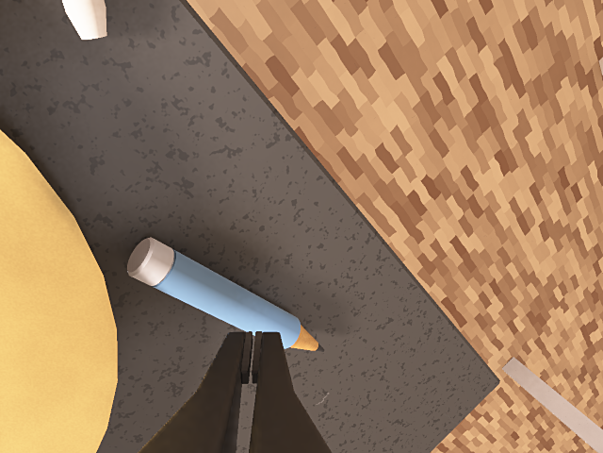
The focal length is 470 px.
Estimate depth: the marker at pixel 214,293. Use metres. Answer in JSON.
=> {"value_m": 0.172}
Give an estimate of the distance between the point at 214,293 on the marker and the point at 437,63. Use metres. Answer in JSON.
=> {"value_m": 1.19}
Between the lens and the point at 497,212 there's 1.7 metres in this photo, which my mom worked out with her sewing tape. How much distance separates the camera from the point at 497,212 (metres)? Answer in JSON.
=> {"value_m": 1.7}
